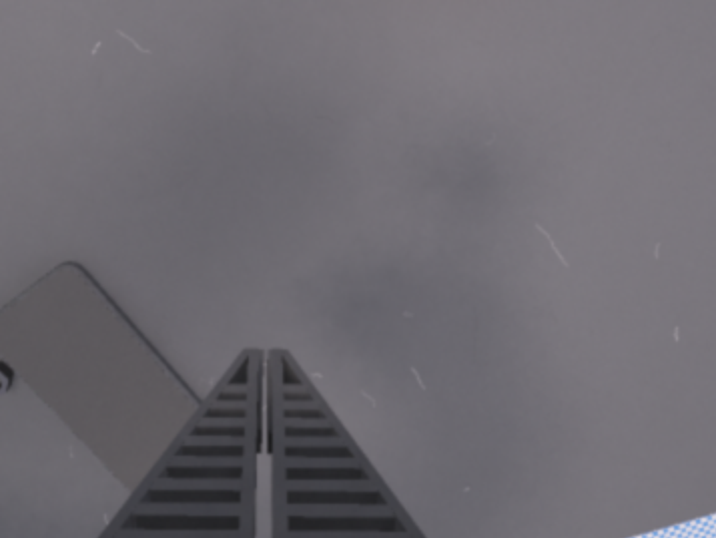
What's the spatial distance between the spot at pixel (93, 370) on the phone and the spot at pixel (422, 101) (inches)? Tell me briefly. About 8.7 in, straight-line.
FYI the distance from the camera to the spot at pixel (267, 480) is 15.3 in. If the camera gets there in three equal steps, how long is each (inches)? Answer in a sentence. That would be 5.1 in.
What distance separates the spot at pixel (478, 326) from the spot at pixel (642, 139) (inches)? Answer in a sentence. It comes to 4.8 in.
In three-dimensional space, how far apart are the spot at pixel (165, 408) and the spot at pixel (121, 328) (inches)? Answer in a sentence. It comes to 2 in.
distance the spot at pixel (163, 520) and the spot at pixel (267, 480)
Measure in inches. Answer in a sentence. It comes to 12.6 in.
